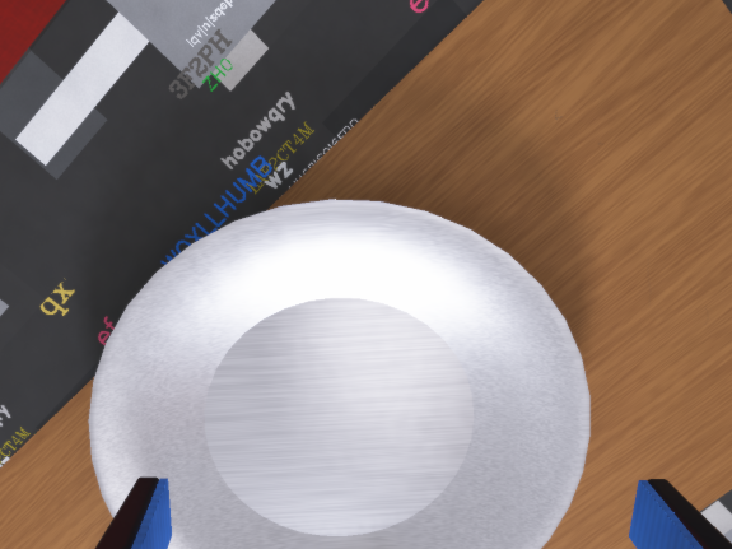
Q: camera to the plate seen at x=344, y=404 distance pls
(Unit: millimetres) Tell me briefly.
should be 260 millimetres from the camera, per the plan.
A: Roughly 322 millimetres.
